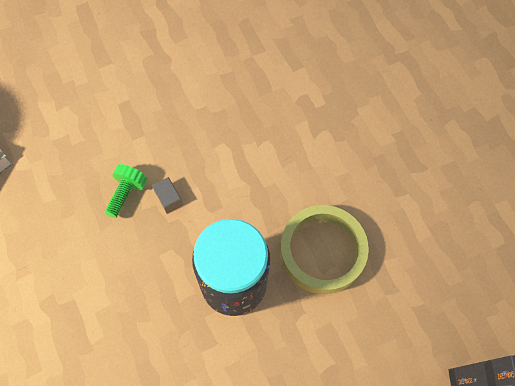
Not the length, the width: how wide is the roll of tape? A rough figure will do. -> My estimate is 0.1m.
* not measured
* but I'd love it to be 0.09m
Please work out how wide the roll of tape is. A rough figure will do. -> The roll of tape: about 0.1m.
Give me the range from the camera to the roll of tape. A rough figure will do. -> That's 0.63m.
